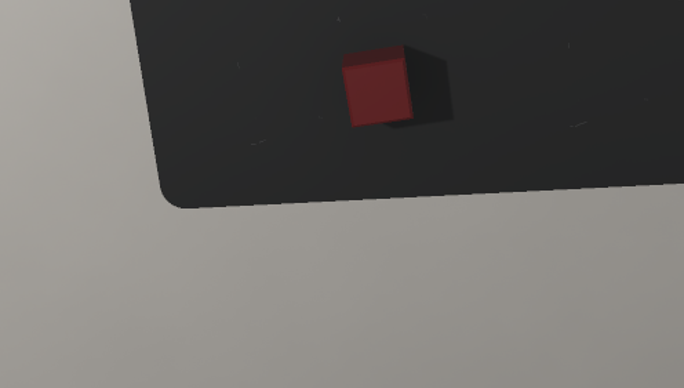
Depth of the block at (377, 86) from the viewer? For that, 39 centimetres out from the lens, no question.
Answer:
39 centimetres.
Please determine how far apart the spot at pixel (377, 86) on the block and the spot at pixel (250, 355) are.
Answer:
17.4 centimetres.
